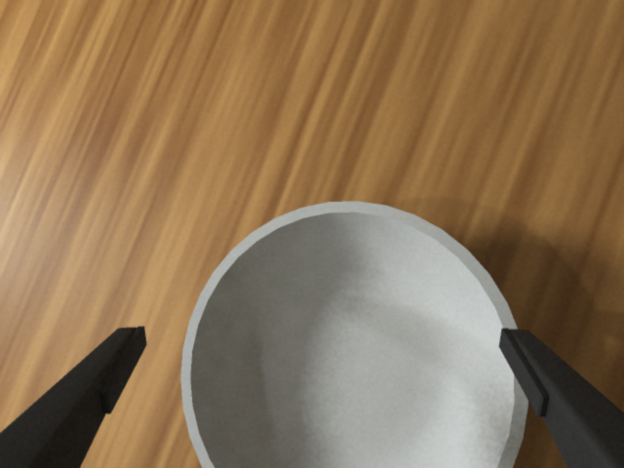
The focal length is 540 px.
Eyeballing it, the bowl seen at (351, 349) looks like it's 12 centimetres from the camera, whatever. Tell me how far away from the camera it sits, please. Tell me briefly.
About 15.3 centimetres from the camera.
